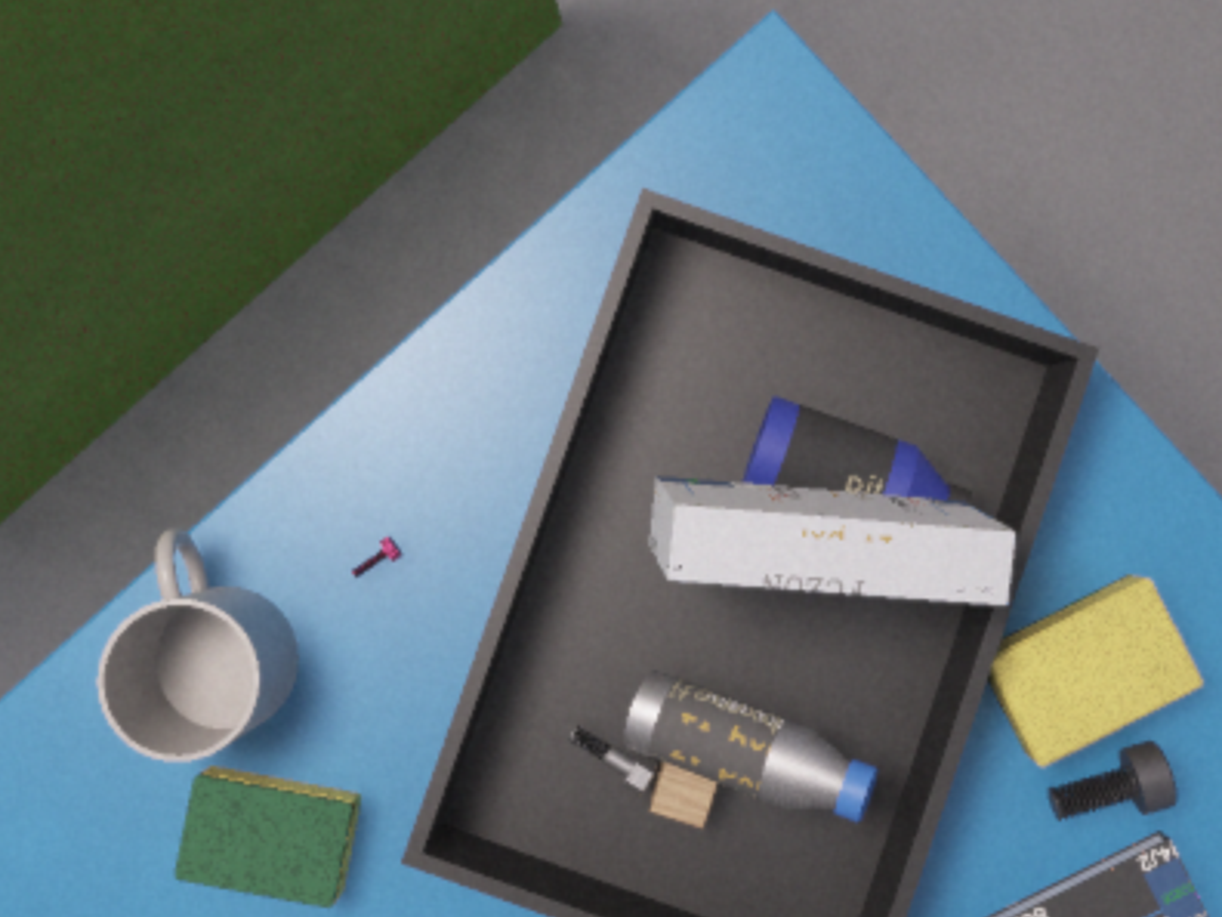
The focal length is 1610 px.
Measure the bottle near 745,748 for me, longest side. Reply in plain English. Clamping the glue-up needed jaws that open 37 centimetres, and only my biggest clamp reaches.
around 13.4 centimetres

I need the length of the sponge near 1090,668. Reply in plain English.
Roughly 10.6 centimetres.

